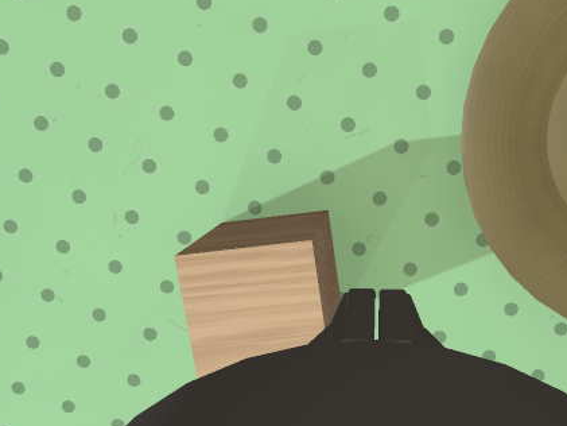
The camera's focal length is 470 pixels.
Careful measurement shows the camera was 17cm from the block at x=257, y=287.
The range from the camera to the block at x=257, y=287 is 17cm.
